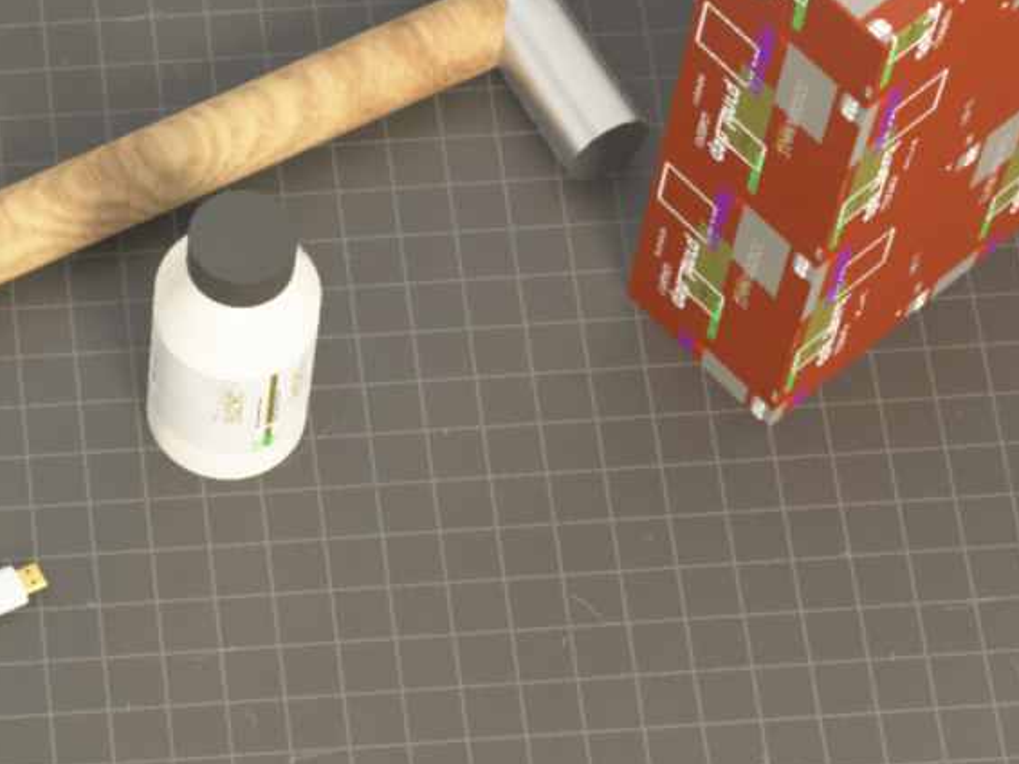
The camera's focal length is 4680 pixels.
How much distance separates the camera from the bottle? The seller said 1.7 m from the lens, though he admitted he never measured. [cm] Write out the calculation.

Actual span ≈ 4.5 cm
Endpoints: (151, 326), (315, 341)
Span in the image = √((315 − 151)² + (341 − 326)²) = 165 px
Depth = focal length × actual span / span in the image = 4680 × 4.5 / 165 = 127.6 cm
